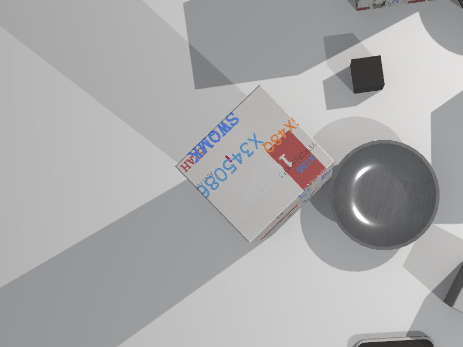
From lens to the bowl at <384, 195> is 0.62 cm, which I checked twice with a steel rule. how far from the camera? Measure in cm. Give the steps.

0.62 cm can't be right, so I'll go by the picture.
Physical size ~ 9.5 cm
Edge pixels: (329, 195), (439, 195)
Size in pixels = 439 - 329 = 110 px
Focal length ~ 710 px
Distance from the camera = focal length * physical size / size in pixels = 710 * 9.5 / 110 = 61.3 cm
